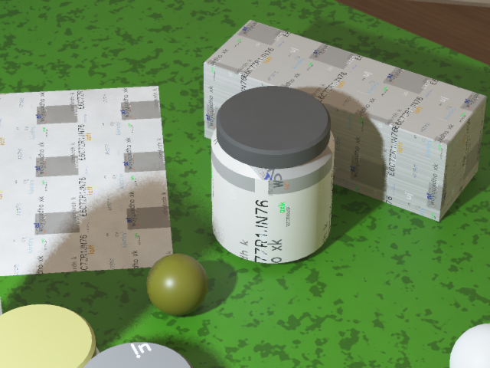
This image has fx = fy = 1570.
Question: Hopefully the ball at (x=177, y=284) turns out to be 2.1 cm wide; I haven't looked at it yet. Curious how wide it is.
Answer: 3.9 cm

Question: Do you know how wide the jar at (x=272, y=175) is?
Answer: 8 cm

